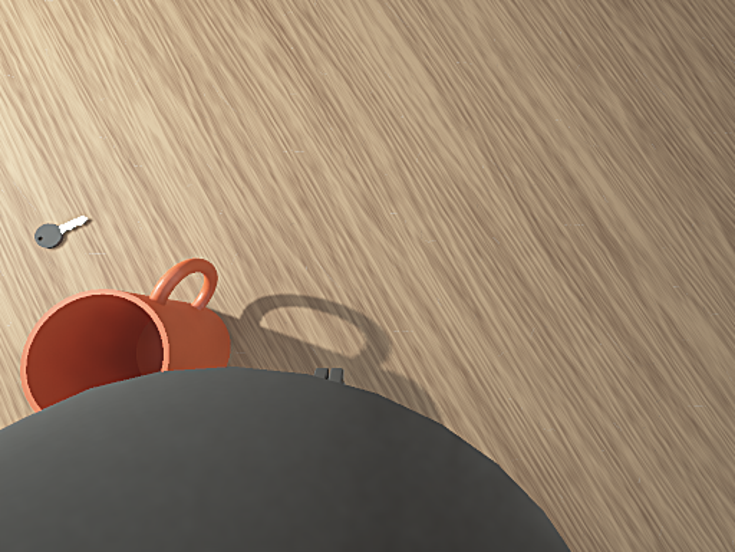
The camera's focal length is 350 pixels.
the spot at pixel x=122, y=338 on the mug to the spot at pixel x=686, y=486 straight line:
49.1 cm.
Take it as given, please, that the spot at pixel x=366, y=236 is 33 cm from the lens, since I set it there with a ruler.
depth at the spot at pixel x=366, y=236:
33 cm.
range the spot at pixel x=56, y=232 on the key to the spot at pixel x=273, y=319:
20.5 cm.
